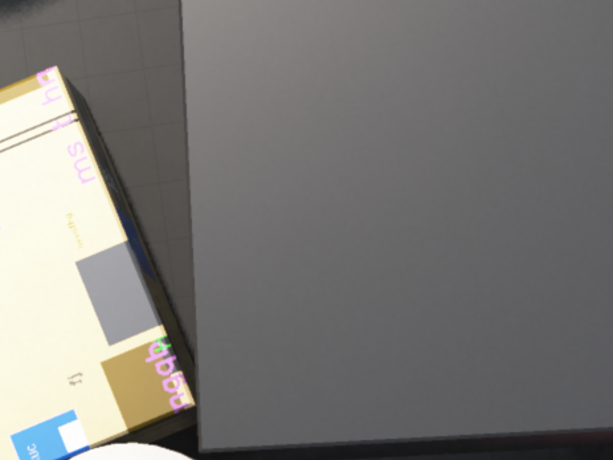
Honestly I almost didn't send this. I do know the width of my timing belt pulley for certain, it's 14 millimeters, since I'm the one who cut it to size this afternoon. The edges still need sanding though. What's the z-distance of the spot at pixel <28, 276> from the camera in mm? 739 millimeters
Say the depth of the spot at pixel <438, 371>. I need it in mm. 702 millimeters
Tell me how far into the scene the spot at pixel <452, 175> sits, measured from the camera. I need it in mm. 707 millimeters
